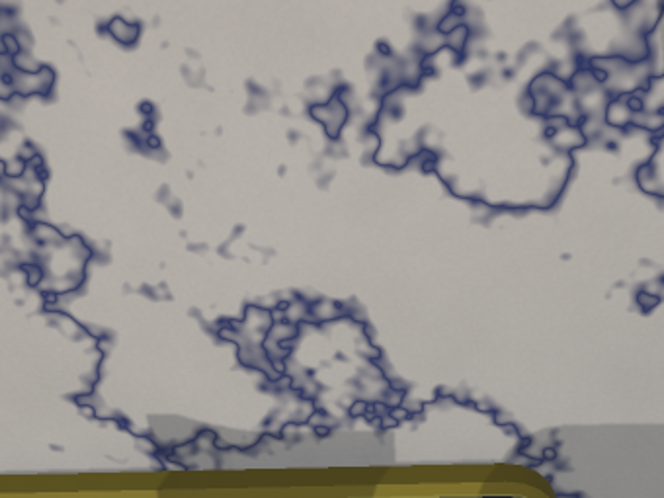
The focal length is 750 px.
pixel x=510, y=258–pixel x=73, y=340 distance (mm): 81
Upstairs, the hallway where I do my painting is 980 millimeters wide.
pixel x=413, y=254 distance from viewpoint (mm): 130
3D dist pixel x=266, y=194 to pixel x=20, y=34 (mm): 45
